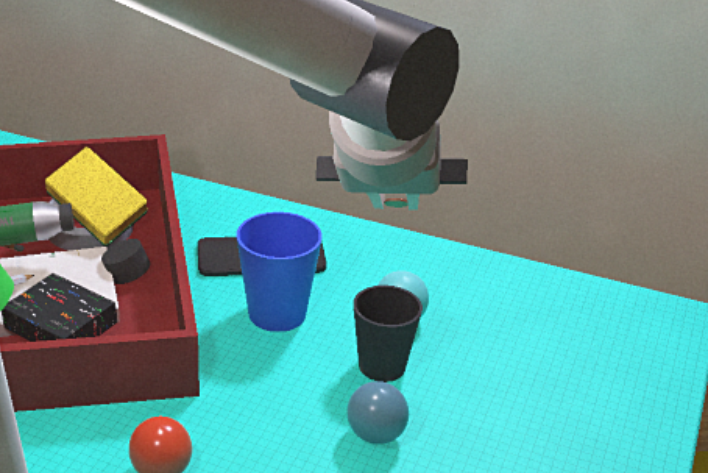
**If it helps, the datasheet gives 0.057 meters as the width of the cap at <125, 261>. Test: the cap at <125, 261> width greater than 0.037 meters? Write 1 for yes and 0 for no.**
1

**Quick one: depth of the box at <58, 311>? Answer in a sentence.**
The z-distance from the camera to the box at <58, 311> is 1.444 meters.

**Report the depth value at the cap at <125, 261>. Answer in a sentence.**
The cap at <125, 261> has a depth from the camera of 1.559 meters.

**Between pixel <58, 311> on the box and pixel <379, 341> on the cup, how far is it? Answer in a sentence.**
The vector from pixel <379, 341> on the cup to pixel <58, 311> on the box has a length of 0.414 meters.

